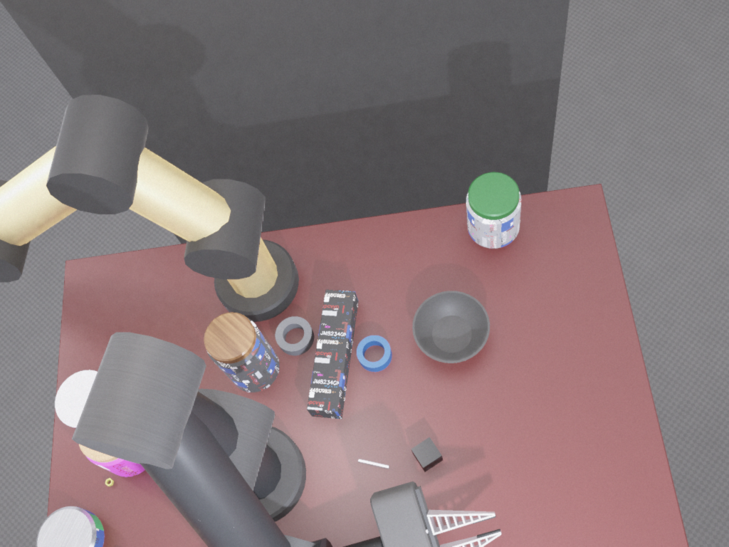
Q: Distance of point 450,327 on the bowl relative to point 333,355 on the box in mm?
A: 175
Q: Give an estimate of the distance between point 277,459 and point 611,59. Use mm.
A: 1729
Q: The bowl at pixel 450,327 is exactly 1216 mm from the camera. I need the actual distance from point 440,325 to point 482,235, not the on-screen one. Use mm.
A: 146
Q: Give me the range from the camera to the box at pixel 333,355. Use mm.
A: 1187
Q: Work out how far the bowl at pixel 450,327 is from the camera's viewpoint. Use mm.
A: 1216
